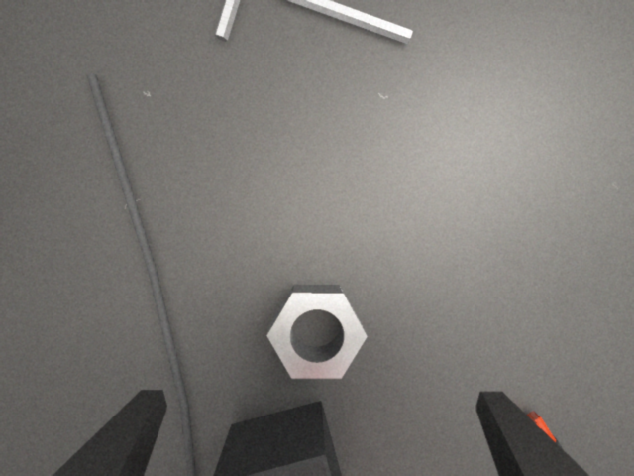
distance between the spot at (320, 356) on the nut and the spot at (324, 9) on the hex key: 0.159 meters
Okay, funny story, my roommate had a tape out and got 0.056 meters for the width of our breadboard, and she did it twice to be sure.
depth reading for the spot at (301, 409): 0.194 meters
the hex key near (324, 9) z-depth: 0.18 meters
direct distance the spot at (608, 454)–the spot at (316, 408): 0.155 meters
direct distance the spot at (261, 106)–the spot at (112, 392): 0.157 meters
